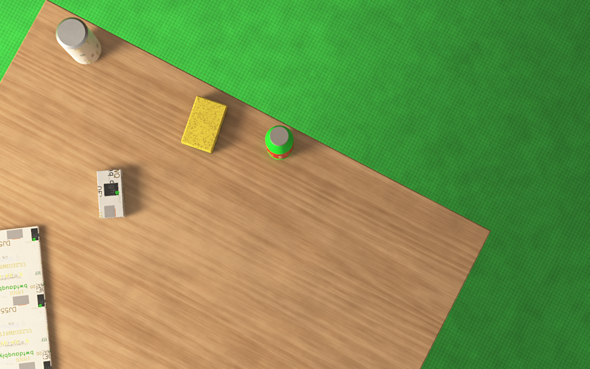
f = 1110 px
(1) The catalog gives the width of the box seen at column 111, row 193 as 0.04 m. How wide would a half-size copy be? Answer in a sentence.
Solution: It works out to 0.02 m.
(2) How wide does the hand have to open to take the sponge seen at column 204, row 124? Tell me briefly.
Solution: 0.05 m wide.
